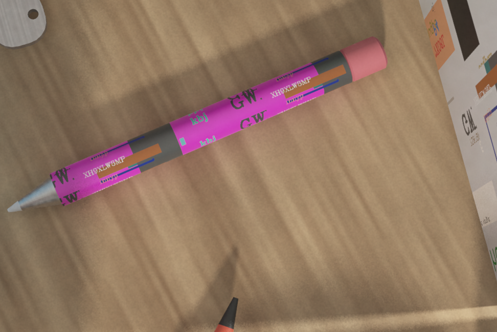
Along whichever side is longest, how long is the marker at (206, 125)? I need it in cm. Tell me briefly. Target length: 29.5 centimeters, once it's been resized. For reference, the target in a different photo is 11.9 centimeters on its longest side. Estimated 14.6 centimeters.
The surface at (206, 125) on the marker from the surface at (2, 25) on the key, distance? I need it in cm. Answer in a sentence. I get 8.6 centimeters.
